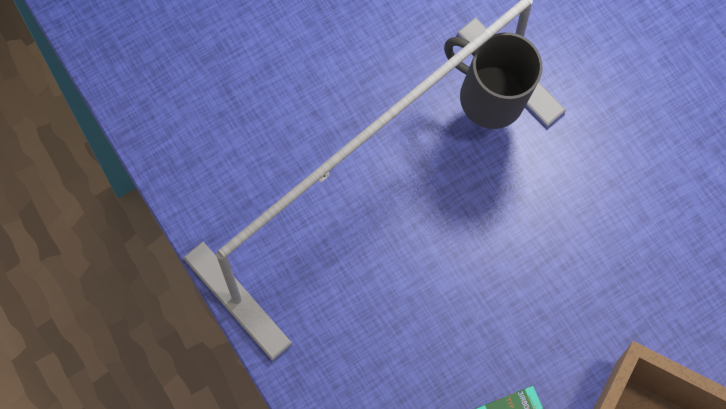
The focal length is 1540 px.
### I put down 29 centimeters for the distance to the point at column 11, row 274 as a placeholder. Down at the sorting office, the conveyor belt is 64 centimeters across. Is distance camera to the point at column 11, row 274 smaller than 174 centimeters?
no

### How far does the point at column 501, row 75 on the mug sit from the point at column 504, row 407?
39 centimeters

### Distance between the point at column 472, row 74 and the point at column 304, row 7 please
31 centimeters

